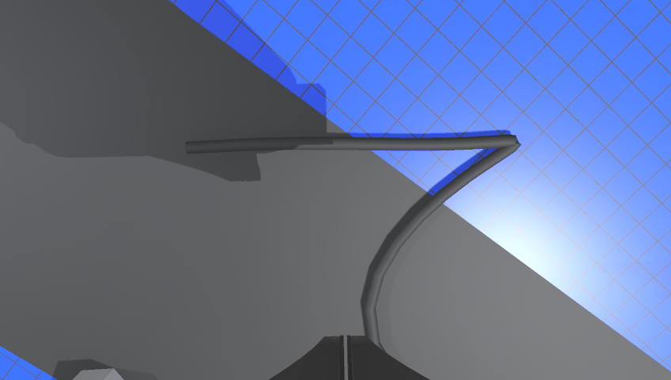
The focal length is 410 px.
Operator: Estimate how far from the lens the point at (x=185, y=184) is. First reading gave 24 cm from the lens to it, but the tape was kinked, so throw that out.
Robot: 20.6 cm
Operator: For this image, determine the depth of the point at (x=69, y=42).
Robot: 19.1 cm
